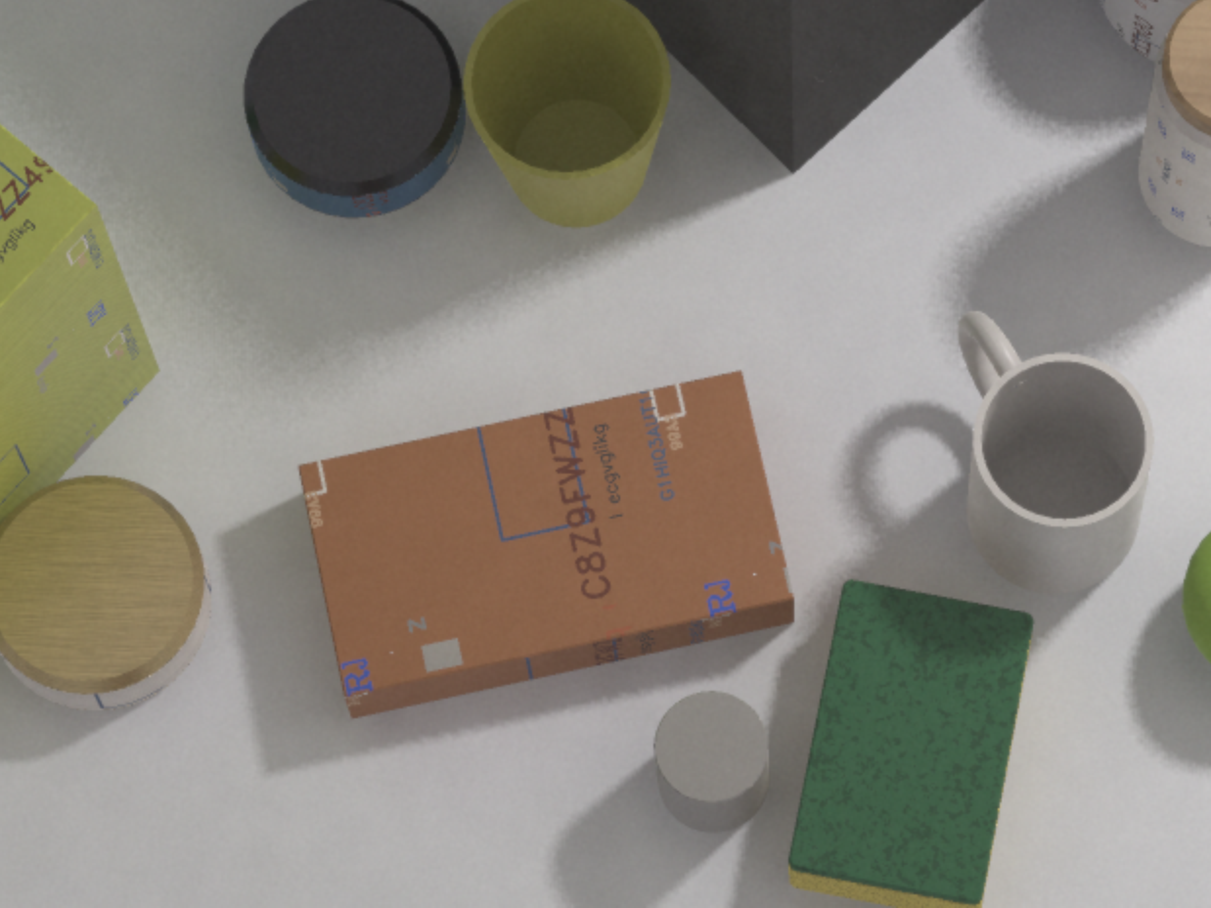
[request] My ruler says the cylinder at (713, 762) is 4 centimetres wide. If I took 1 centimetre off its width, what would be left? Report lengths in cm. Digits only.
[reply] 3
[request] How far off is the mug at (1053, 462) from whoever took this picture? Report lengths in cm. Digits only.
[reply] 209
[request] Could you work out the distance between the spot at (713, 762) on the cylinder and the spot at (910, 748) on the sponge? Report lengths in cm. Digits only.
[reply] 7
